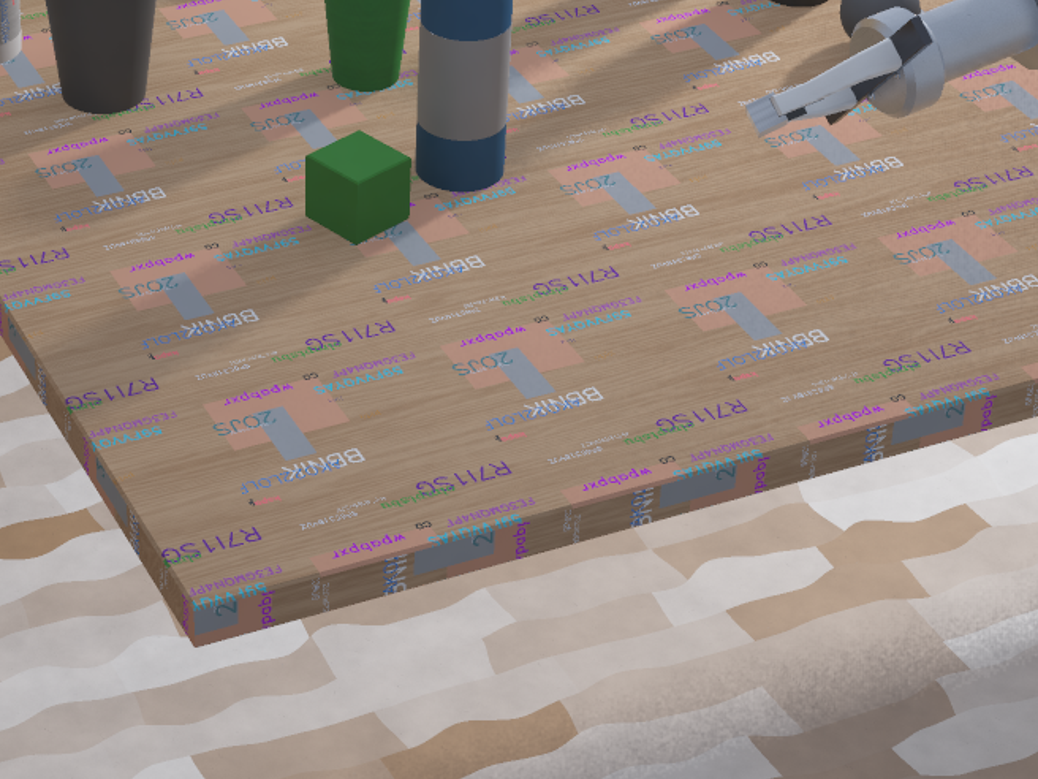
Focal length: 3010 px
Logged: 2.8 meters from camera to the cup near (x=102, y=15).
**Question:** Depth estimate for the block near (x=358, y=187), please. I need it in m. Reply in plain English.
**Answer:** Depth: 2.64 meters.

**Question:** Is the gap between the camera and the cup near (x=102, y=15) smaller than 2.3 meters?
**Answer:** No.

